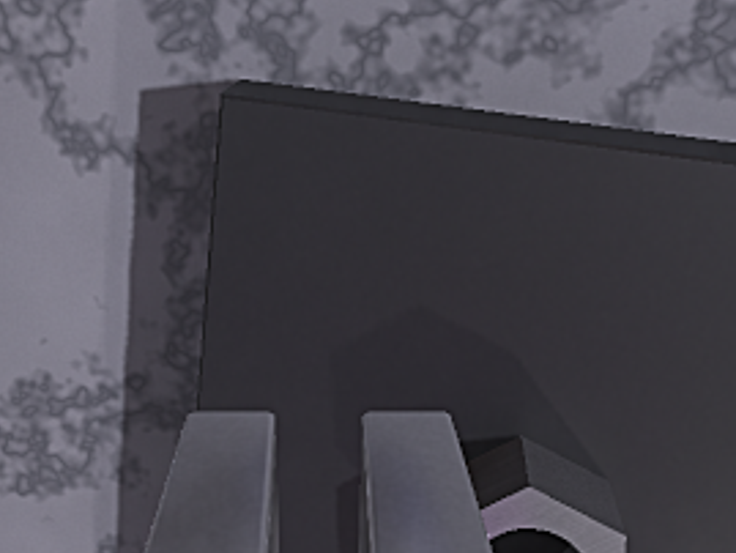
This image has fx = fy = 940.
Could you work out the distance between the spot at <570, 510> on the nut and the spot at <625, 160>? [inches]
2.8 in
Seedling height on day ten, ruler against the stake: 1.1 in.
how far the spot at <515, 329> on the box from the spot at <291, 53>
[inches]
3.1 in
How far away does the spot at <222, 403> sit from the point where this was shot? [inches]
8.5 in
